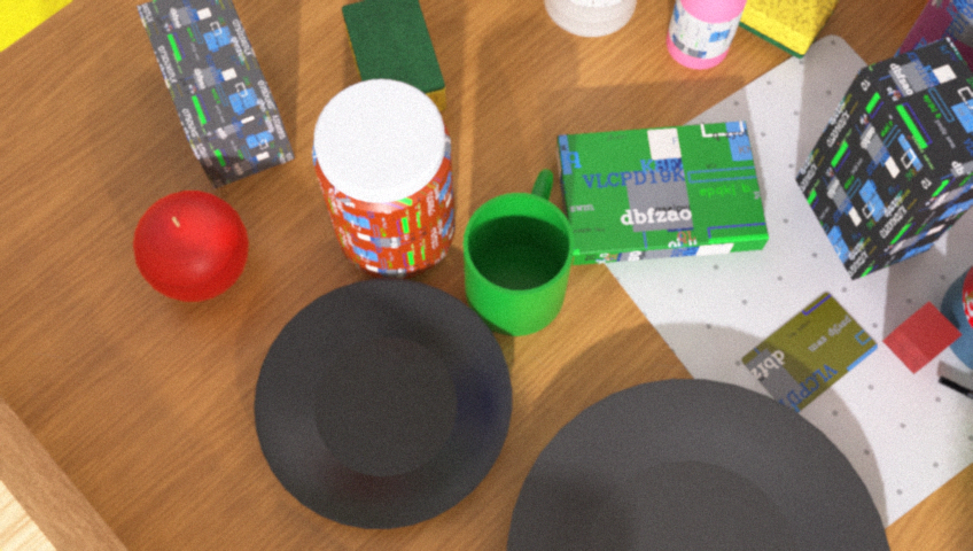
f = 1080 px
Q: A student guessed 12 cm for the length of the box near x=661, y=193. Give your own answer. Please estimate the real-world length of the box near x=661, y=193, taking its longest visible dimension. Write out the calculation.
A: Distance from the camera ~ 79.4 cm
Edges: (562, 200), (758, 184)
Size in pixels = sqrt((758 - 562)**2 + (200 - 184)**2) = 197 px
Actual size = distance from the camera * size in pixels / focal length = 79.4 * 197 / 1080 = 14.5 cm
